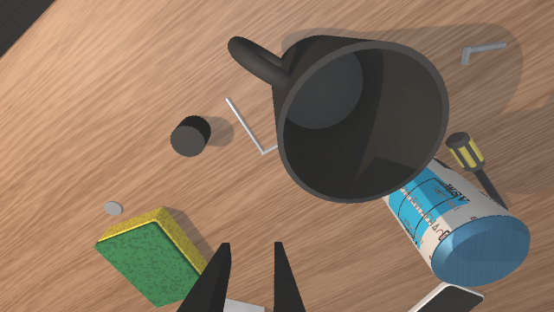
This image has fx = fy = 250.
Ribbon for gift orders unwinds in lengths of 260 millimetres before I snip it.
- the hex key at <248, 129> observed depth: 237 millimetres
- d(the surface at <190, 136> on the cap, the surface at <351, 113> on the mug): 143 millimetres
